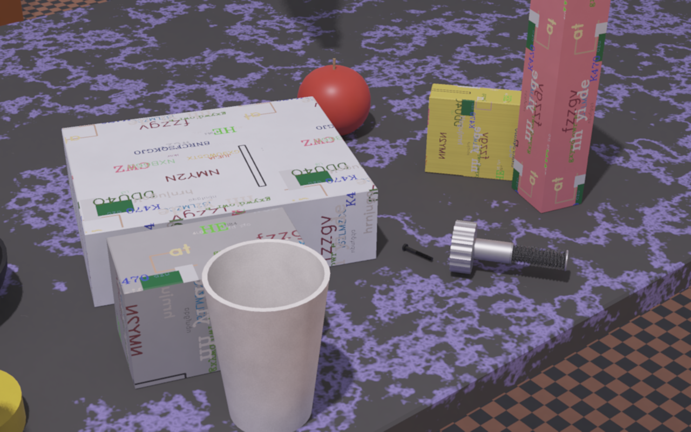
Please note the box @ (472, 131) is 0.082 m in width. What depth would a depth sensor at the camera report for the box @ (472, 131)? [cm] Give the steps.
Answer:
Physical size ≈ 8.2 cm (from the question)
Endpoints: (427, 127), (516, 135)
Size in the image = √((516 − 427)² + (135 − 127)²) = 89 px
Focal length ≈ 1070 px
Distance from the camera = focal length × physical size ÷ size in the image = 1070 × 8.2 ÷ 89 = 98.6 cm
